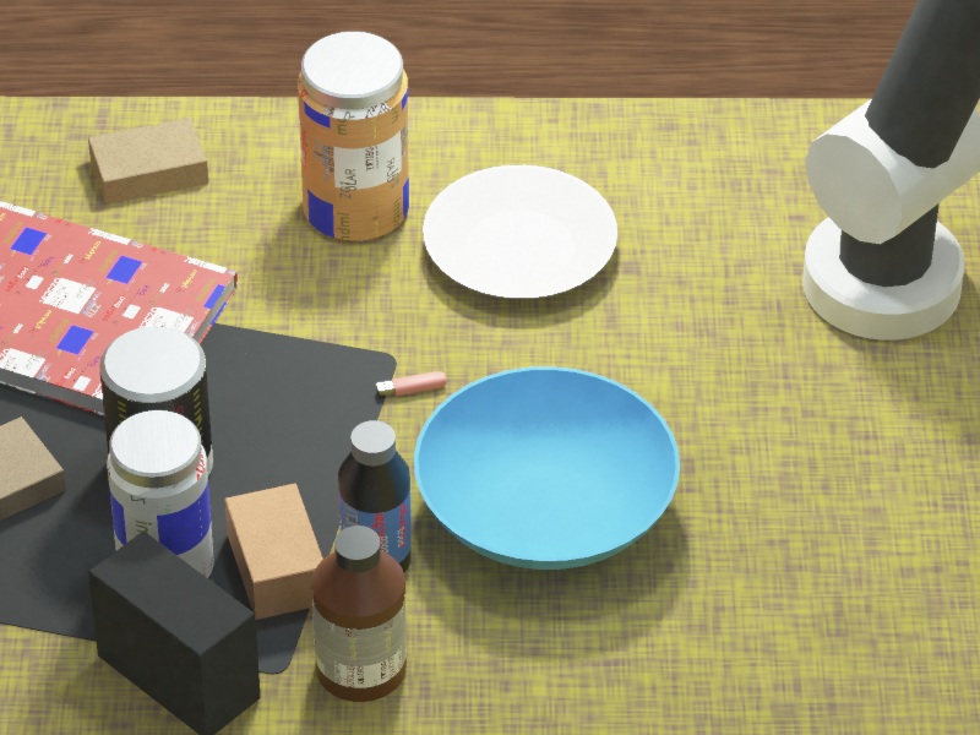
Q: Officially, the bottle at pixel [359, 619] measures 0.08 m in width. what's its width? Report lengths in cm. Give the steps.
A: Physical size = 8.0 cm (given)
There's nothing to calculate: the width is 8.0 cm.
